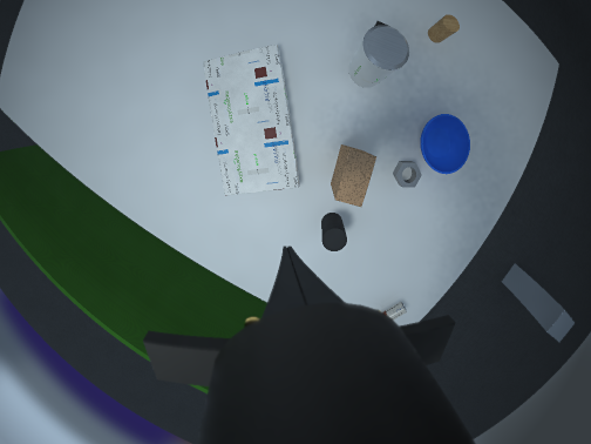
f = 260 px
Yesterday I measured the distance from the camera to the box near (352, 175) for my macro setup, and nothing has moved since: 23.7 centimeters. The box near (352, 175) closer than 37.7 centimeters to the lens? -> Yes.
